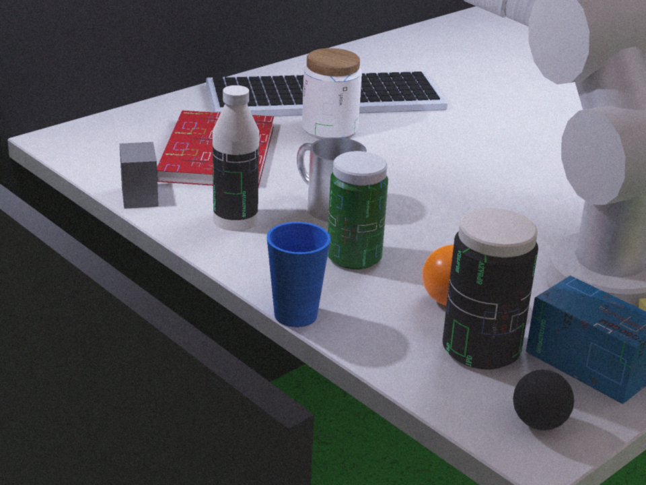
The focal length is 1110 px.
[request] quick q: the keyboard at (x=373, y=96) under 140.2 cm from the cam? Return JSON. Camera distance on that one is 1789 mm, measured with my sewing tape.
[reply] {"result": false}
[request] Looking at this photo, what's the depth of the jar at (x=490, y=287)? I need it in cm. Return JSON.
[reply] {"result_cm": 113.3}
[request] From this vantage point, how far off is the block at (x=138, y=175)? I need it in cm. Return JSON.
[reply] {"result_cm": 144.7}
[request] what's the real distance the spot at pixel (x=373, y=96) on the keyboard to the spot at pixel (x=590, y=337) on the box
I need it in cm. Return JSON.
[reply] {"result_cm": 74.8}
